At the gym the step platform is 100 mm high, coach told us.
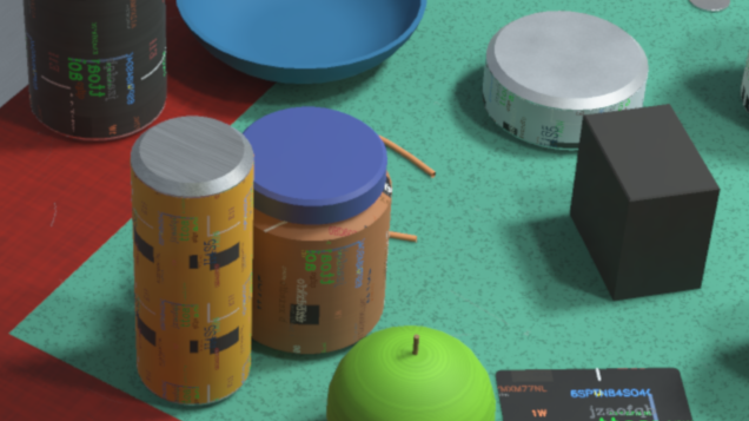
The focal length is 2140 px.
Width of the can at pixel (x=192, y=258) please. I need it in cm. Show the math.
Depth ~ 93.7 cm
Edge pixels: (133, 261), (251, 261)
Apparent size = 251 - 133 = 118 px
Physical size = depth * apparent size / focal length = 93.7 * 118 / 2140 = 5.2 cm
